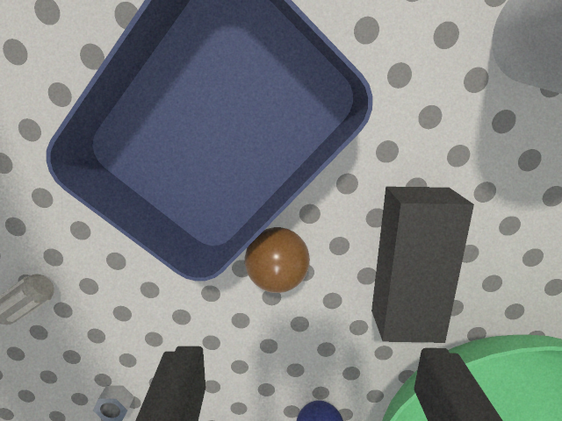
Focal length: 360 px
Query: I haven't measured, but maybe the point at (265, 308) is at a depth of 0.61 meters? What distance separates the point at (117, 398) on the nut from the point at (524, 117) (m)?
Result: 0.362 meters
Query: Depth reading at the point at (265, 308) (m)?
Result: 0.275 meters
